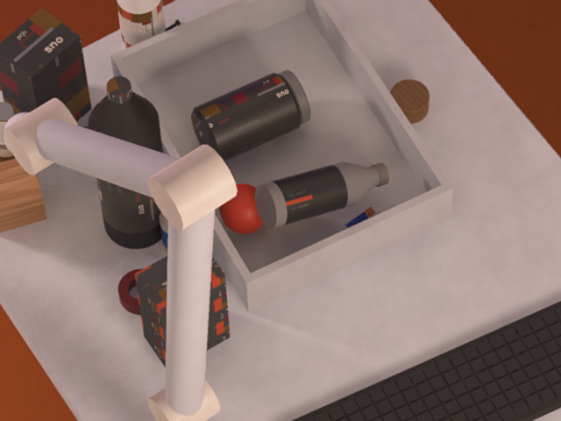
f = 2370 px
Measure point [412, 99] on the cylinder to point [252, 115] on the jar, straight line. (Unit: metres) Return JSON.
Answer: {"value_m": 0.23}
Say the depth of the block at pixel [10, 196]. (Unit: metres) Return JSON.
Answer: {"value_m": 3.07}
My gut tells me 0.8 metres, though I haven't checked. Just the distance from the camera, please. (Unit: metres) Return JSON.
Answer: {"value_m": 3.07}
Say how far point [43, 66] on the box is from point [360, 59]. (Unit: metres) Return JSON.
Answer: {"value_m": 0.43}
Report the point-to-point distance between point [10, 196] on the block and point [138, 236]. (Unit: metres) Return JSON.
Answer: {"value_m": 0.17}
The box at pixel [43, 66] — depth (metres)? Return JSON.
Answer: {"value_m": 3.06}
